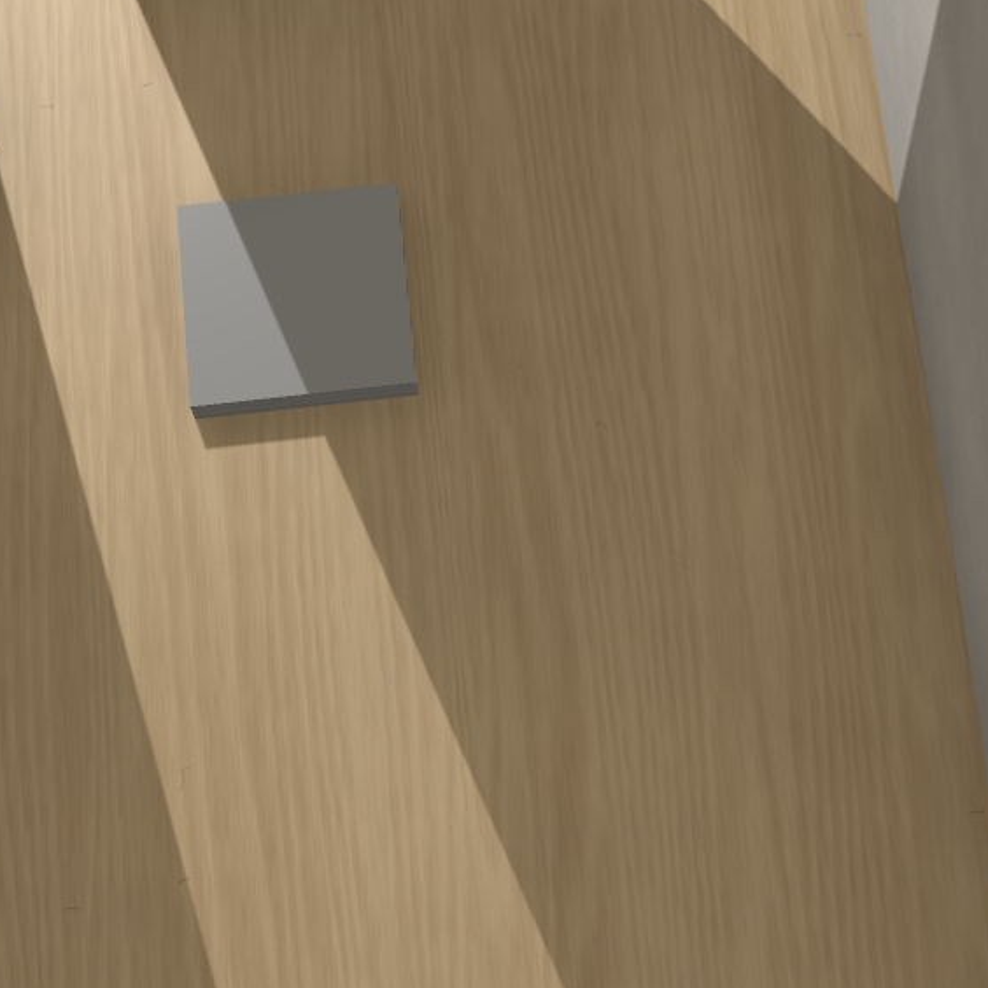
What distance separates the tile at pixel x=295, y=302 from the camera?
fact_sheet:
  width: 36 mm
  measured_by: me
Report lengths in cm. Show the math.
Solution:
True size = 3.6 cm (given)
Edges: (184, 312), (407, 290)
Size in the image = √((407 - 184)² + (312 - 290)²) = 224 px
Focal length ≈ 2570 px
Depth = focal length · true size / size in the image = 2570 · 3.6 / 224 = 41.3 cm
